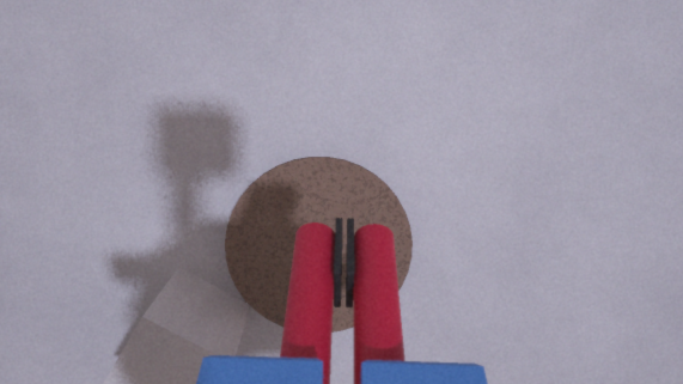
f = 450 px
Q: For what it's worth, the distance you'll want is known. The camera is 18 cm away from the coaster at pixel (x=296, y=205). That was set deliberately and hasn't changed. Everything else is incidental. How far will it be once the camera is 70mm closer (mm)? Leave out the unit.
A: 110
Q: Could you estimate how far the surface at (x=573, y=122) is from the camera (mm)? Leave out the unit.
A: 179
